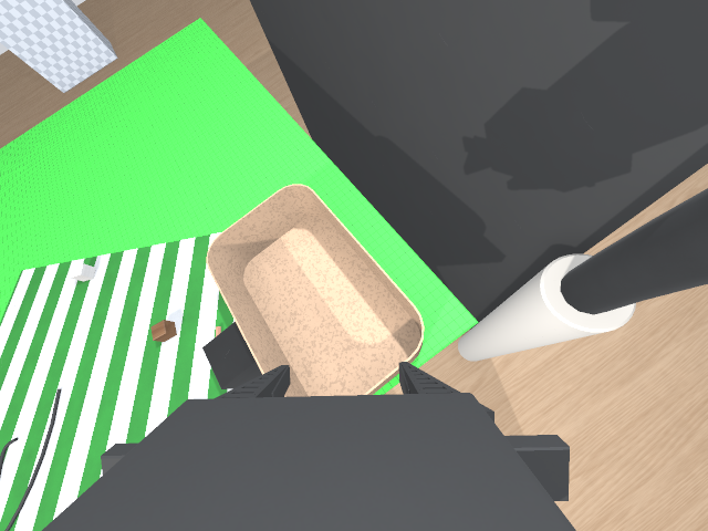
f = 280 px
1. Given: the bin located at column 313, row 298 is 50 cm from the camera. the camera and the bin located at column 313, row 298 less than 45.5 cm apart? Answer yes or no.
No.
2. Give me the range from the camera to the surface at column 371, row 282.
Approx. 48.8 cm.
